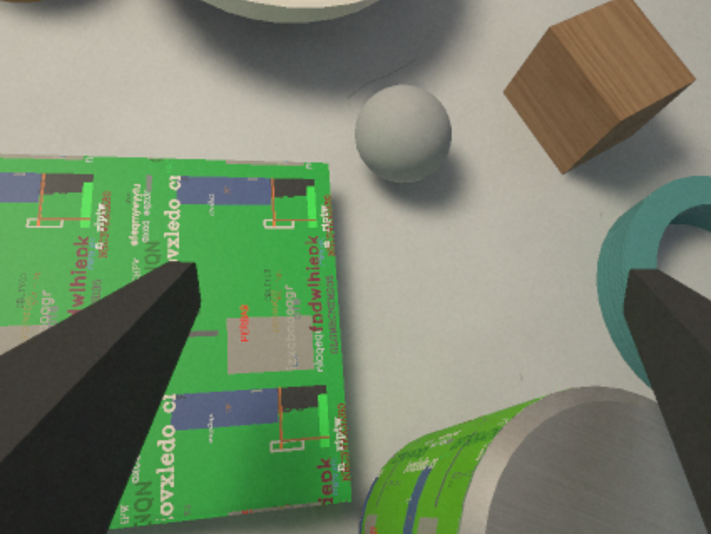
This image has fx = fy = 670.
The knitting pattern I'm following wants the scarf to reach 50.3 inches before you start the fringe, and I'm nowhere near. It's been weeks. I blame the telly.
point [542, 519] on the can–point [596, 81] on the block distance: 7.3 inches
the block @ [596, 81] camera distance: 10.3 inches
